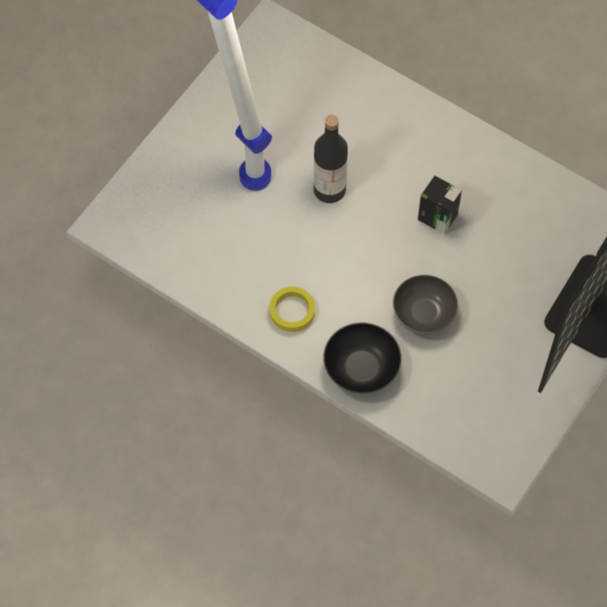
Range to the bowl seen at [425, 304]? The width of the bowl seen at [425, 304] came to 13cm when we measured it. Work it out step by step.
Real size = 13.0 cm (from the question)
Edge pixels: (393, 304), (457, 304)
Apparent size = 457 - 393 = 64 px
Focal length ~ 1780 px
Depth = focal length * real size / apparent size = 1780 * 13.0 / 64 = 361.6 cm
